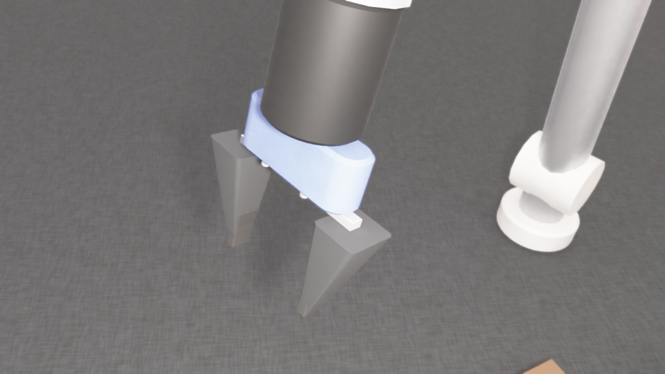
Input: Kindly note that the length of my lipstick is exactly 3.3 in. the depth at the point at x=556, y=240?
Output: 30.9 in
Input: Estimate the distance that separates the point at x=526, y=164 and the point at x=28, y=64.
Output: 35.4 in
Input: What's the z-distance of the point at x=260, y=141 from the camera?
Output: 13 in
